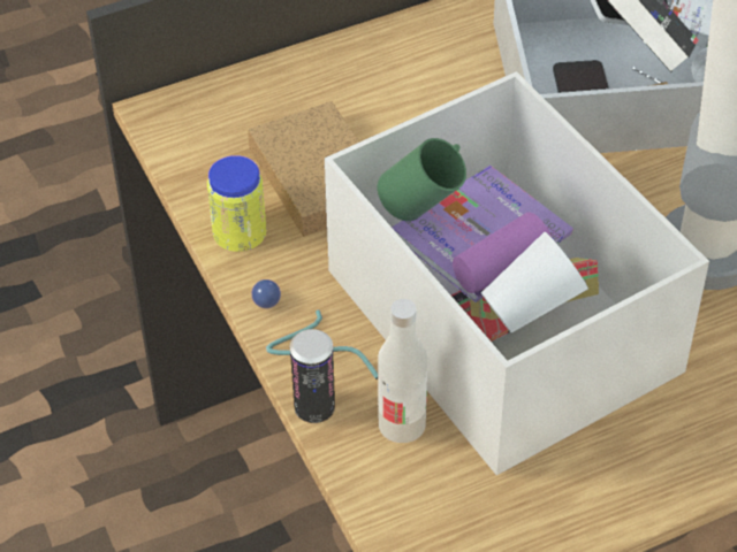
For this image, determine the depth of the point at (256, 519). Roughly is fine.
roughly 10 ft
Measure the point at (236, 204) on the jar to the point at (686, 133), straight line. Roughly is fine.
roughly 2 ft
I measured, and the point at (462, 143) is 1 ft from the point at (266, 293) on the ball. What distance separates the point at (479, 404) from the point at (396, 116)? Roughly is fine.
roughly 2 ft
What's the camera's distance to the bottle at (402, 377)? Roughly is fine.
roughly 6 ft
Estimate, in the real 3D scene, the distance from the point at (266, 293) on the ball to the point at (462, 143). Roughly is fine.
1 ft
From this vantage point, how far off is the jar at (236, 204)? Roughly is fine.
roughly 7 ft
